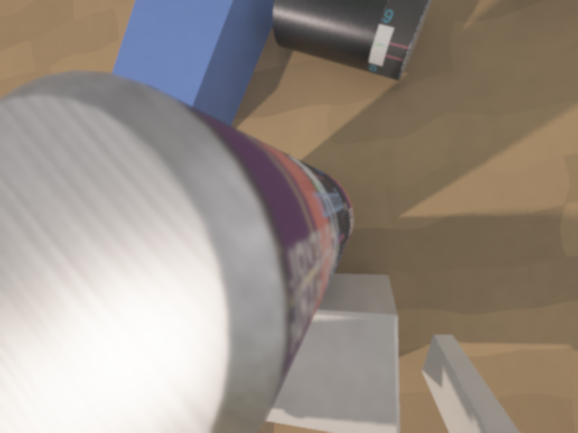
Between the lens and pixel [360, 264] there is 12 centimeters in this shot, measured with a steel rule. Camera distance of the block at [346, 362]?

8.1 centimeters

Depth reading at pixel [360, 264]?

12 centimeters

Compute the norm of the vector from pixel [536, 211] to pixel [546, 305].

3.4 centimeters

